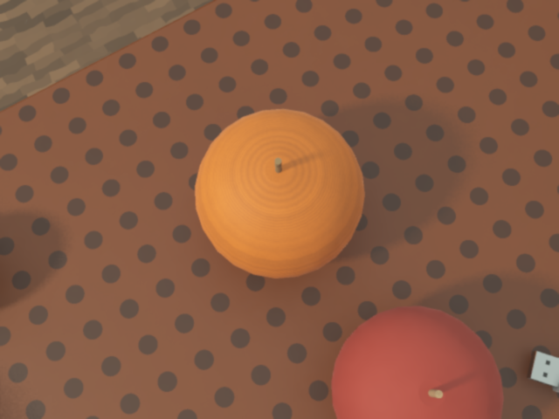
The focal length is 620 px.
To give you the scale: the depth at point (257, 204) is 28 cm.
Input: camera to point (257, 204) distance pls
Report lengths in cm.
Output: 28 cm
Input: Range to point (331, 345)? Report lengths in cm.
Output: approximately 33.9 cm
